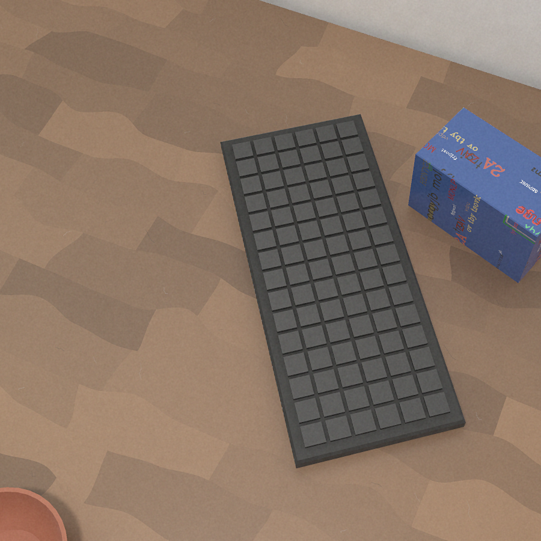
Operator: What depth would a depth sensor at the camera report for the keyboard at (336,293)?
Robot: Around 67.1 centimetres
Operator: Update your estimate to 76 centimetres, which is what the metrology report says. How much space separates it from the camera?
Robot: 76 centimetres
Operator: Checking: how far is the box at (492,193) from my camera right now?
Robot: Around 73.3 centimetres
